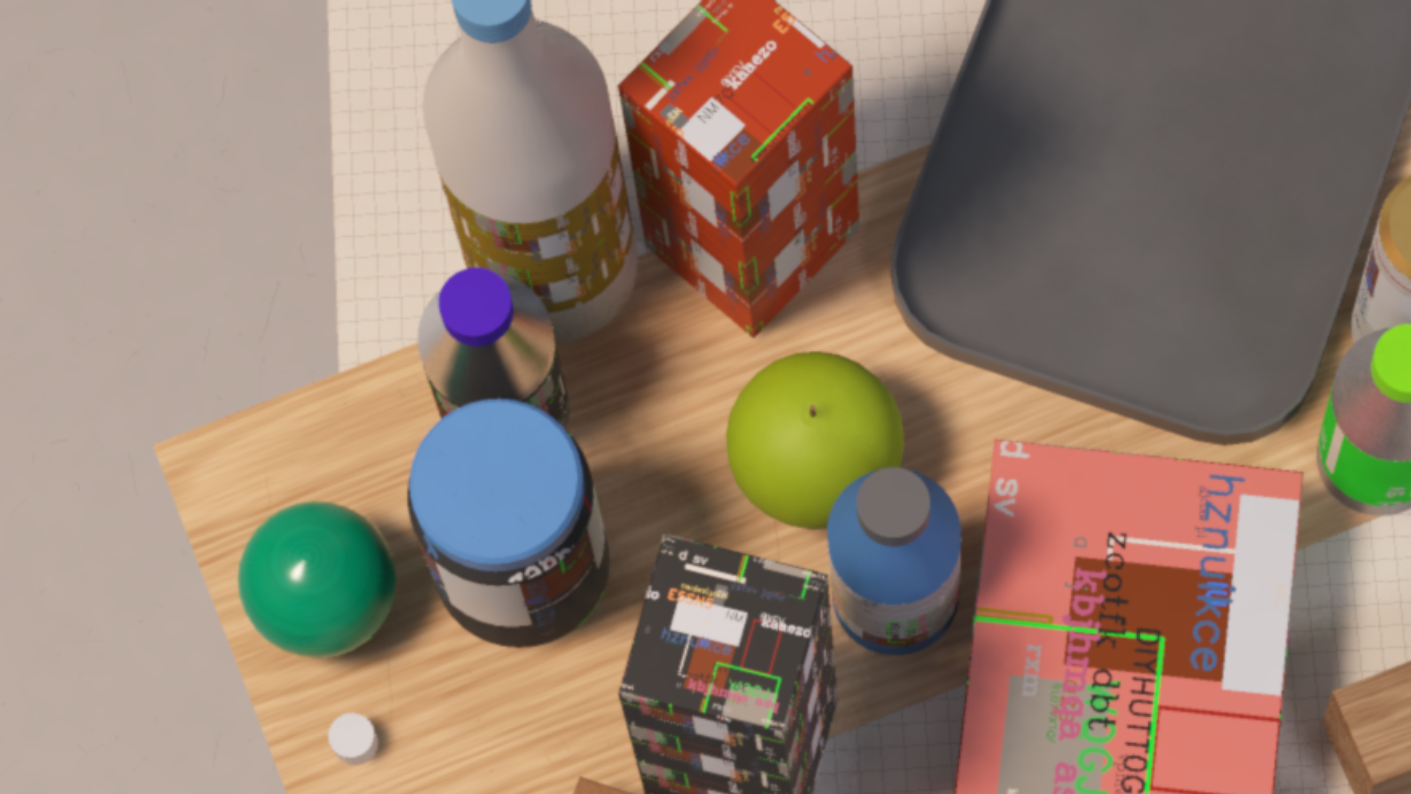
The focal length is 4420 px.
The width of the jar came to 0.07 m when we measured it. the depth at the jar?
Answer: around 1.68 m
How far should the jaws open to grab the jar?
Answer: 0.07 m
